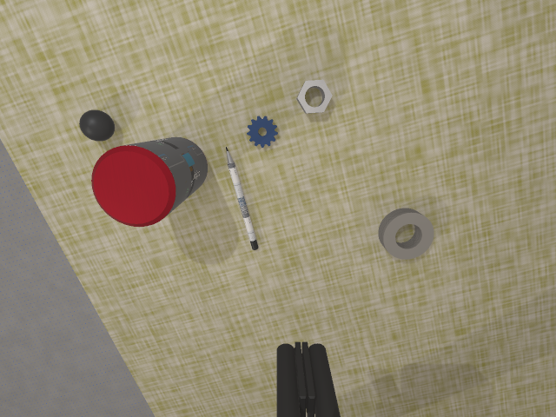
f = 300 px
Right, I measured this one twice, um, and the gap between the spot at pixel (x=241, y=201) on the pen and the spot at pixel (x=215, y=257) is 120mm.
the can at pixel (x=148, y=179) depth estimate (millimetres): 314
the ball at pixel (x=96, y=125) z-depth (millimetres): 419
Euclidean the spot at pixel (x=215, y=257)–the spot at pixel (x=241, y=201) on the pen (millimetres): 120
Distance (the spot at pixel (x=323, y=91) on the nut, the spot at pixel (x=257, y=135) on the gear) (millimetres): 116
